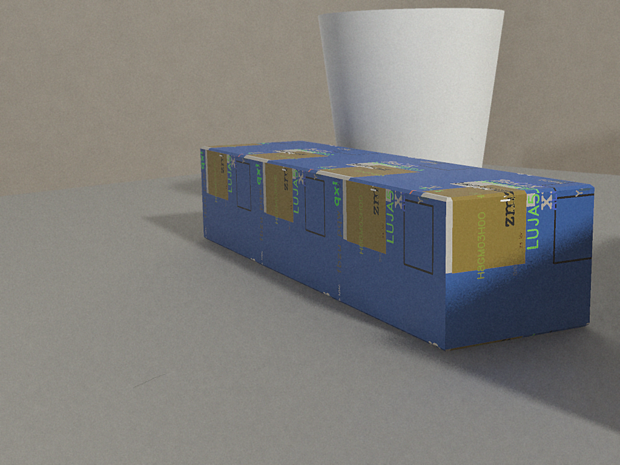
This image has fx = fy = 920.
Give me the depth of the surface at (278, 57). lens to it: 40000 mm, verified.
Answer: It looks closer to 2945 mm, so I'd double-check that 40000 mm.
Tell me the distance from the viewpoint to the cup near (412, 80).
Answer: 351 mm
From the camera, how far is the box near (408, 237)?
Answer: 234 mm
